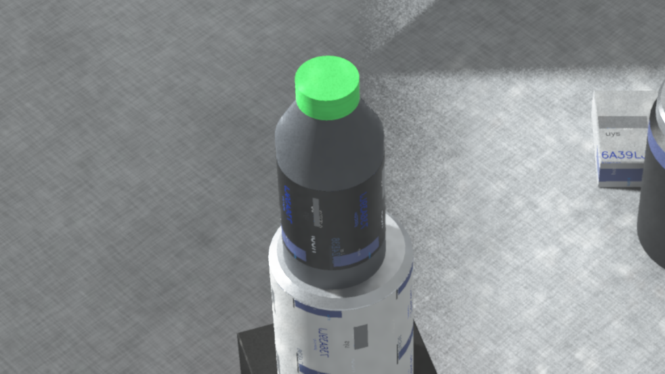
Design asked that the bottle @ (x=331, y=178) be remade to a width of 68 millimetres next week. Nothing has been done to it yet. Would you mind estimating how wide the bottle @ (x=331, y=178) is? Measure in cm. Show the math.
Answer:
Depth ≈ 97.1 cm
Edges: (277, 173), (384, 171)
Span in pixels = √((384 − 277)² + (173 − 171)²) = 107 px
Focal length ≈ 2020 px
True span = depth × span in pixels ÷ focal length = 97.1 × 107 ÷ 2020 = 5.1 cm
